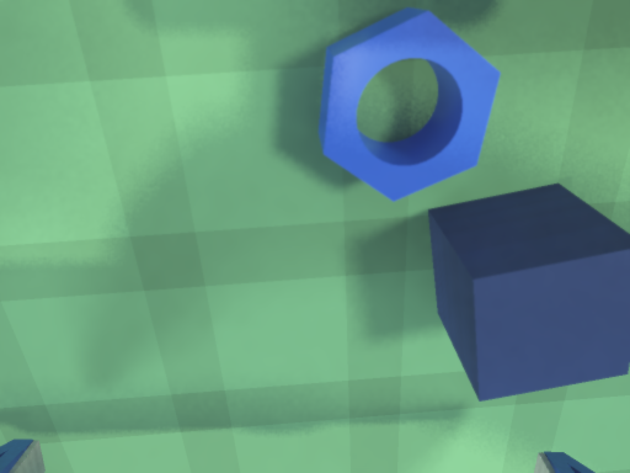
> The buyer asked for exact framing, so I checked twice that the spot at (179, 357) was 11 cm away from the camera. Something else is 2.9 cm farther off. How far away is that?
13.9 cm
